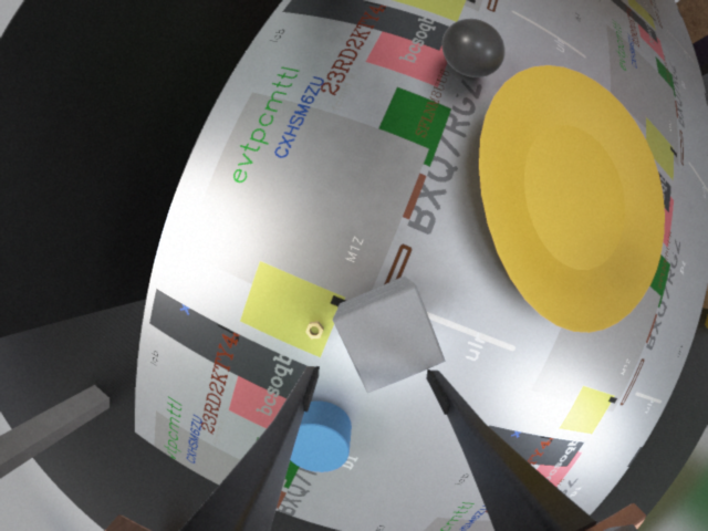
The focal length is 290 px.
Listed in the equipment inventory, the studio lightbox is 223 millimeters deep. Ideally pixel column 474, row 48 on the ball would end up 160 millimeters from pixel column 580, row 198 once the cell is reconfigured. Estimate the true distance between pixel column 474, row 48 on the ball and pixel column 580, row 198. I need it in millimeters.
128
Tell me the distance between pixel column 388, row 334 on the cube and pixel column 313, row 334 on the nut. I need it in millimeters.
60
